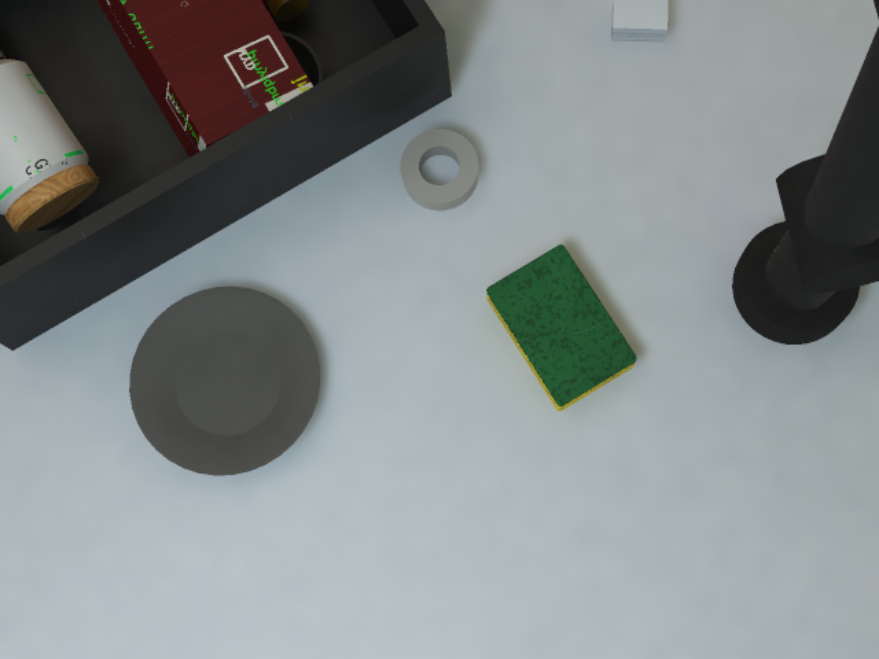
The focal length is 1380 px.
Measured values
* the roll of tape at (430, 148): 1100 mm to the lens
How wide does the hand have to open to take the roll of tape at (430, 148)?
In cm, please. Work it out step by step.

Depth ≈ 110.0 cm (your figure)
Opposite edges: (400, 169), (478, 169)
Size in the image = 478 − 400 = 78 px
True size = depth × size in the image / focal length = 110.0 × 78 / 1380 = 6.2 cm
